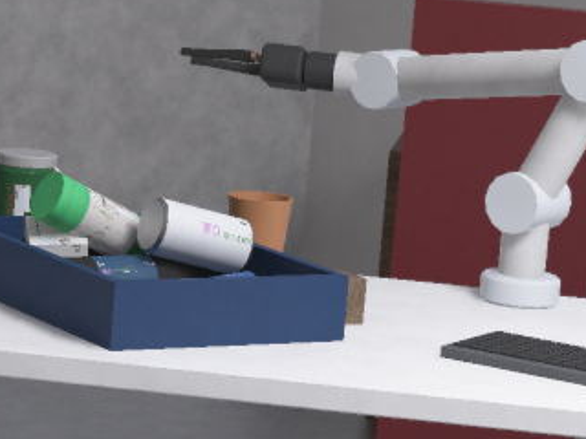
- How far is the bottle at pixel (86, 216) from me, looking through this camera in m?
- Its depth is about 3.5 meters.
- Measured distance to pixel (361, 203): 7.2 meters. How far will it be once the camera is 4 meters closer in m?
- That comes to 3.2 meters.
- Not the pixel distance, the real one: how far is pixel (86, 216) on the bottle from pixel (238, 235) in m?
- It comes to 0.2 meters.
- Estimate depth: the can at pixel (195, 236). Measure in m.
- That's 3.5 meters.
